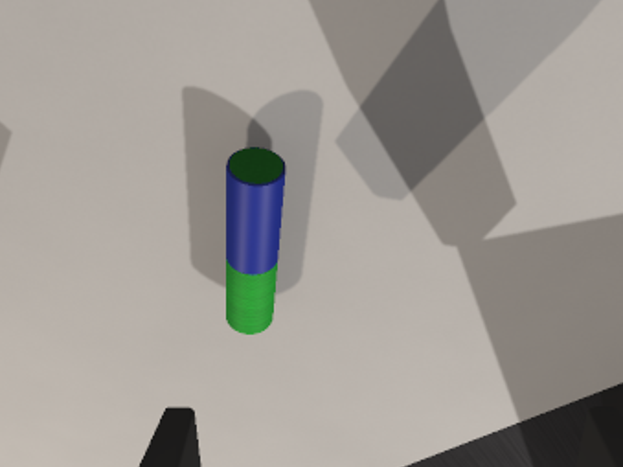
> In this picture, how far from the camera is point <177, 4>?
Along the camera's viewing axis, point <177, 4> is 0.112 metres out.
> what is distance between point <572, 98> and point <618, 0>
The 3D distance between point <572, 98> and point <618, 0> comes to 0.017 metres.
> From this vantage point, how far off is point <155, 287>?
The camera is separated from point <155, 287> by 0.163 metres.
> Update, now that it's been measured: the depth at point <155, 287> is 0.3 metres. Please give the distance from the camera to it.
Point <155, 287> is at a depth of 0.3 metres.
